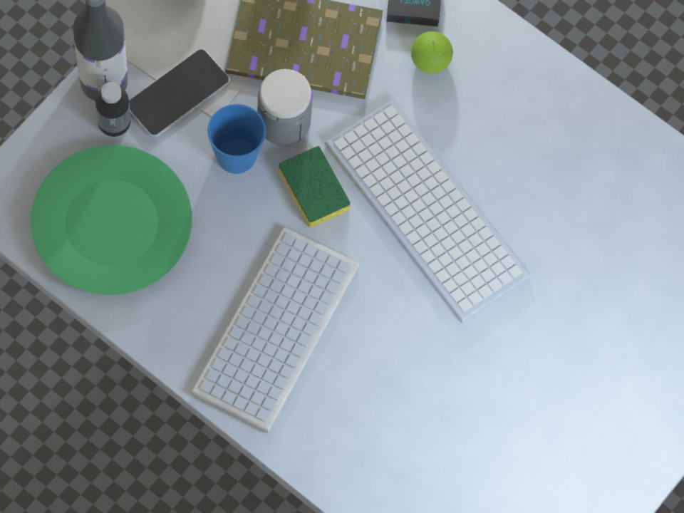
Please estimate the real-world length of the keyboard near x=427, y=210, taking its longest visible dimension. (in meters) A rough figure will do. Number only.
0.4
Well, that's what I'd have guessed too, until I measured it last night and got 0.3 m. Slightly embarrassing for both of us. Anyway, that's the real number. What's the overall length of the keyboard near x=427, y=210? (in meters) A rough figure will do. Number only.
0.3
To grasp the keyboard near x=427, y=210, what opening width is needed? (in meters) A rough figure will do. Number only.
0.1
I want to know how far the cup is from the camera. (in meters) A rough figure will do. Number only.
3.1
